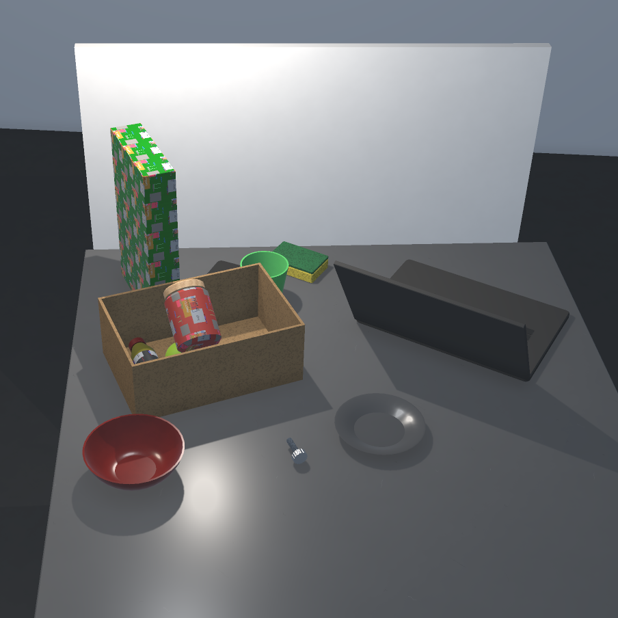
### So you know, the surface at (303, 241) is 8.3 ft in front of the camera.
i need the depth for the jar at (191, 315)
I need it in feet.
6

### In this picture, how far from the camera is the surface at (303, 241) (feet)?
8.3

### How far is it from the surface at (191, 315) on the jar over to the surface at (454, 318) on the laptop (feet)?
1.4

